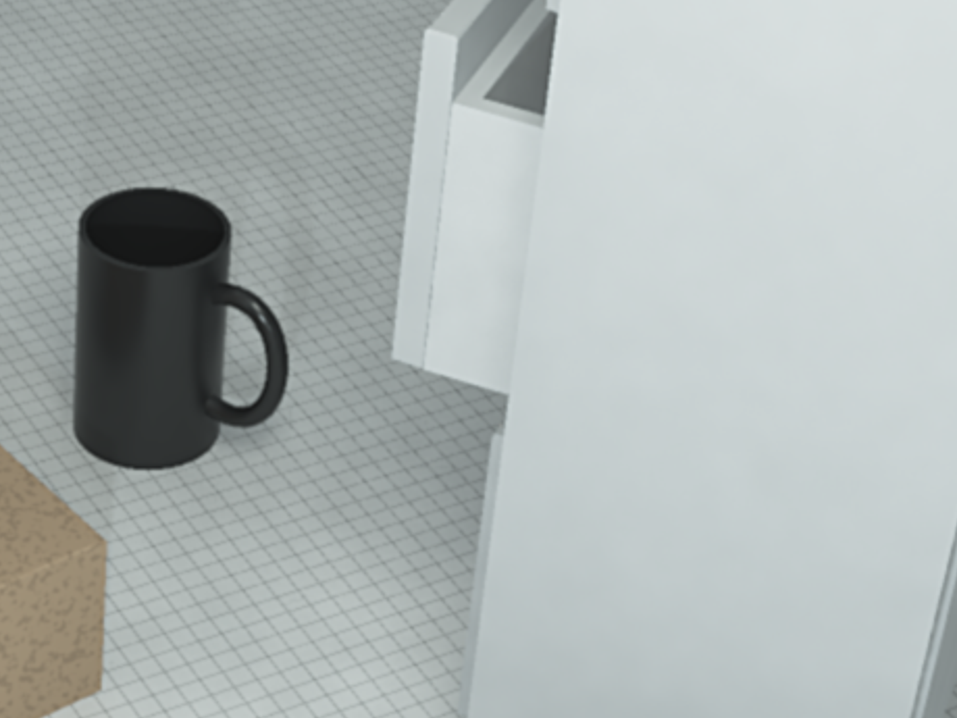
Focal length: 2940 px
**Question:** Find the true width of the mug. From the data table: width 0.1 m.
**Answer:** 0.1 m.

